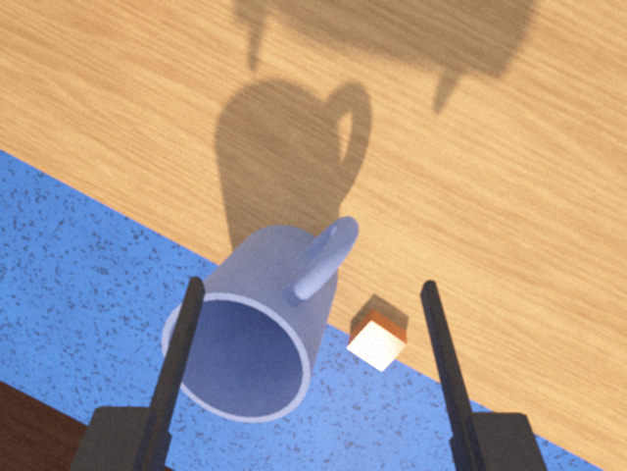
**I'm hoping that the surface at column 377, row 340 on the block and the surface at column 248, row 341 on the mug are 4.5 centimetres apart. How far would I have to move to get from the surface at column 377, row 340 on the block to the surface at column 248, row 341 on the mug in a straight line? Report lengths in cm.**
Around 7.6 centimetres.

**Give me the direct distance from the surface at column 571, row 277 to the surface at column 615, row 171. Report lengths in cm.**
About 5.7 centimetres.

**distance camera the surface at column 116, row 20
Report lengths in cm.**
Somewhere near 19.7 centimetres.

